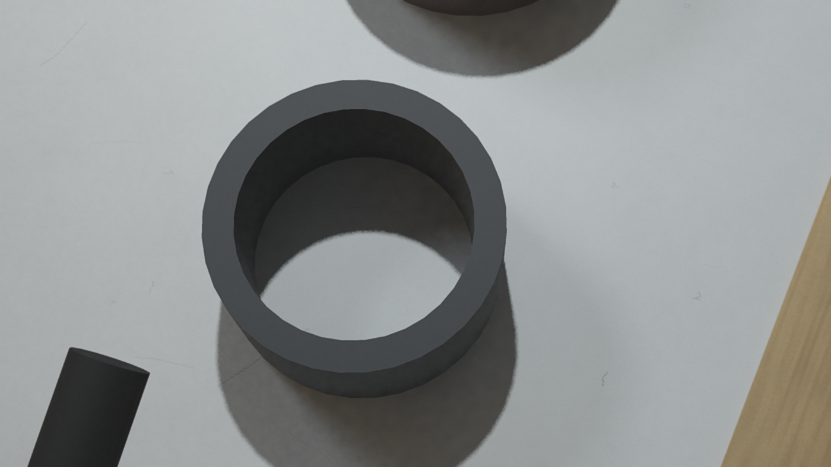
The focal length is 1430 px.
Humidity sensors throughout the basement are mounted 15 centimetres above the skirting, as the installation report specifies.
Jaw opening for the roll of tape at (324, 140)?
I'd say 9.6 centimetres.
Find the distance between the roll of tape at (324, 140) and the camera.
Around 48.4 centimetres.
